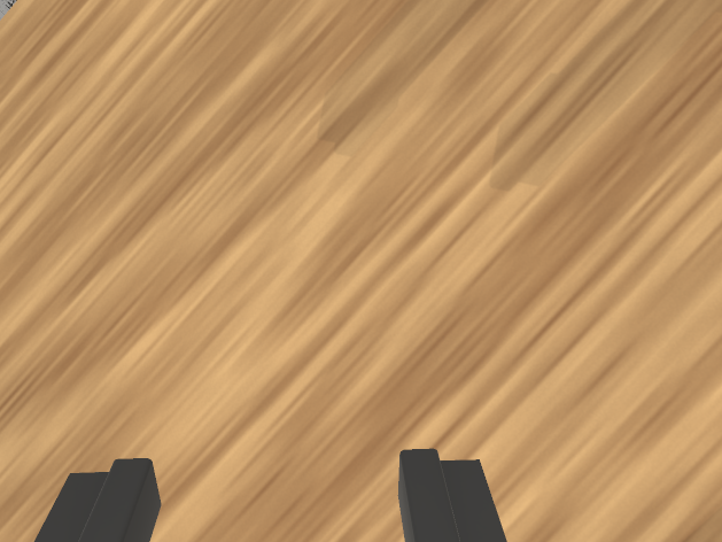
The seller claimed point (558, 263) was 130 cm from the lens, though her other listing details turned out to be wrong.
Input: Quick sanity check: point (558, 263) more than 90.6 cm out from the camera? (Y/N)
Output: N
